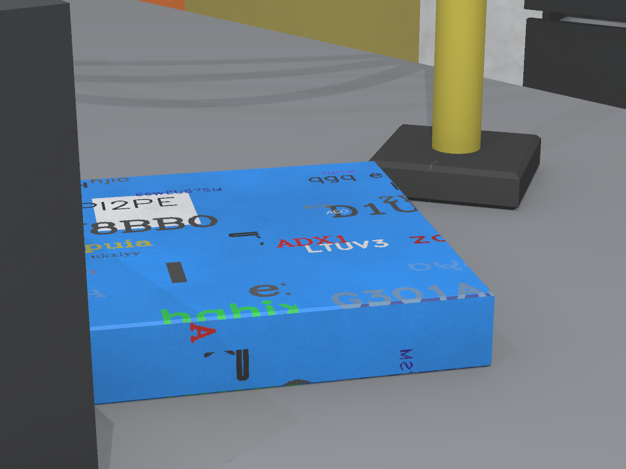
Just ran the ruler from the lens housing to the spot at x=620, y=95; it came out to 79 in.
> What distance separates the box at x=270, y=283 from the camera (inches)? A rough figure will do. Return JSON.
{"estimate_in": 15}
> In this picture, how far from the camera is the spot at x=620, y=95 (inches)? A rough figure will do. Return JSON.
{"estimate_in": 79}
